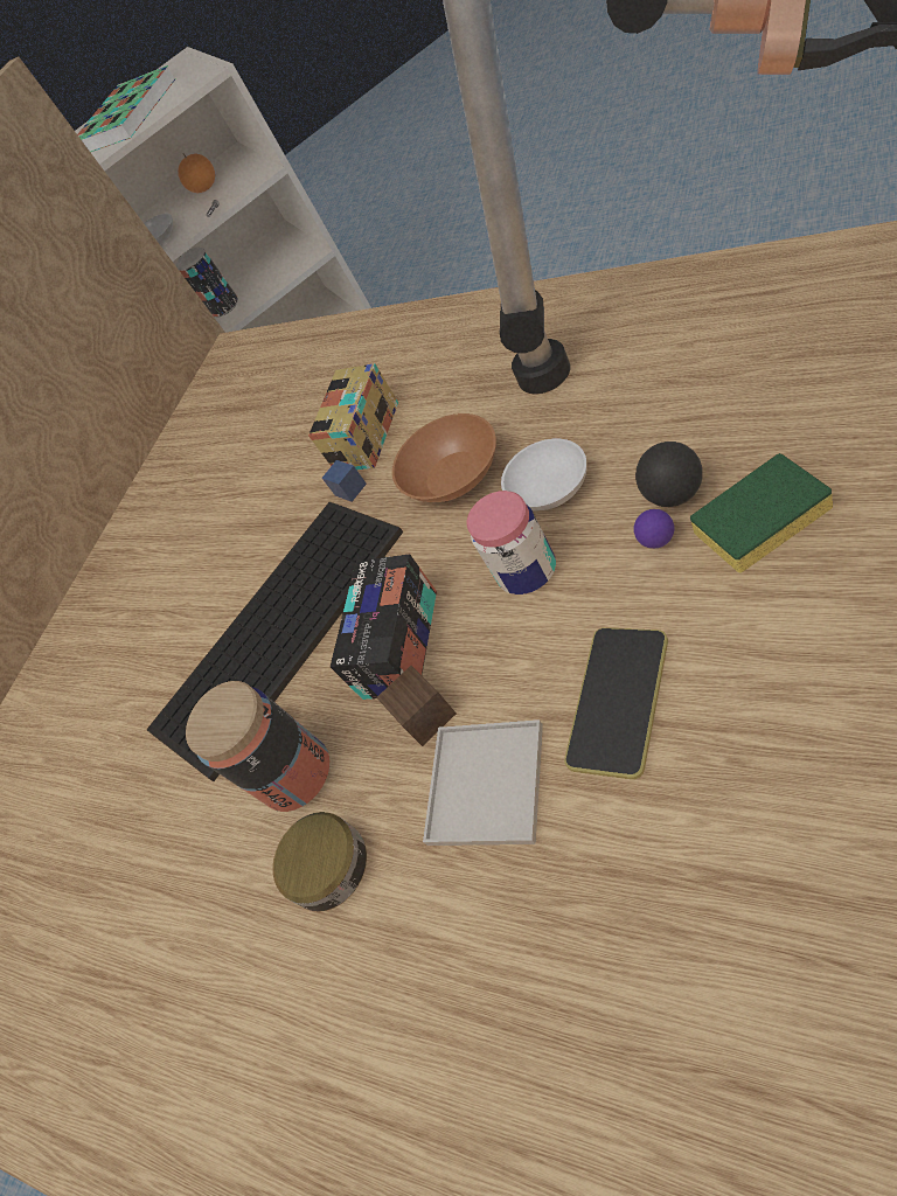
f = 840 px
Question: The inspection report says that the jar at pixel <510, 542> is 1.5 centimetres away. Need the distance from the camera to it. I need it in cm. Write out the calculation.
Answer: 1.5 centimetres can't be right, so I'll go by the picture.
Physical size ≈ 6.5 cm
Opposite edges: (481, 557), (540, 528)
Apparent size = √((540 − 481)² + (557 − 528)²) = 66 px
Depth = focal length × physical size / apparent size = 840 × 6.5 / 66 = 82.7 cm
